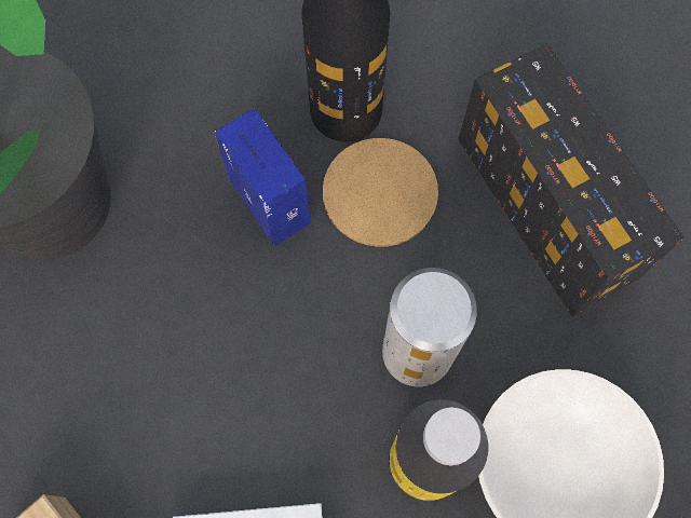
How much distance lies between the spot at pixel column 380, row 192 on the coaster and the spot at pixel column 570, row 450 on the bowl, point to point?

Close to 24.3 centimetres.

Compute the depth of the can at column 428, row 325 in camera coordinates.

It's roughly 52.5 centimetres from the lens.

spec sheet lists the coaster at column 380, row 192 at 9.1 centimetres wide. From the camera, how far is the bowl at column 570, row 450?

The depth is 62.9 centimetres.

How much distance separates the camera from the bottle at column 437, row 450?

That's 46.9 centimetres.

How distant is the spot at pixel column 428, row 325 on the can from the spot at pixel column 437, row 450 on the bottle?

8.4 centimetres

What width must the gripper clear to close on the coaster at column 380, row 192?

9.1 centimetres, as you mentioned.

